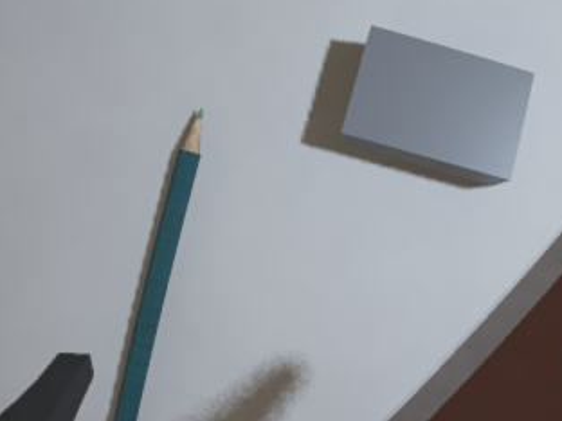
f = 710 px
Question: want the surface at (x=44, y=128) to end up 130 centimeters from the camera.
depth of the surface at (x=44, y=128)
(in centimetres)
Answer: 23.5 cm

